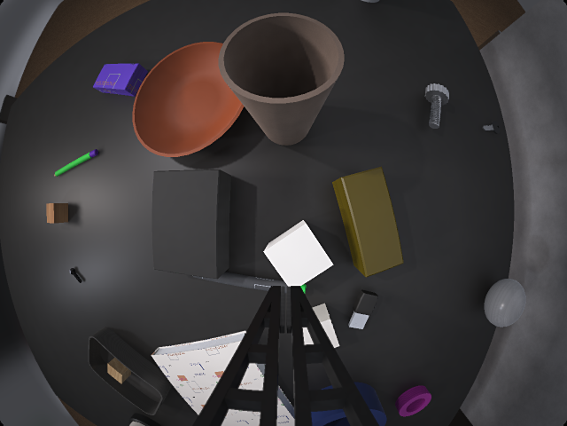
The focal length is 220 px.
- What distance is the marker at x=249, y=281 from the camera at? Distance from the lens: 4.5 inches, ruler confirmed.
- 4.5 inches
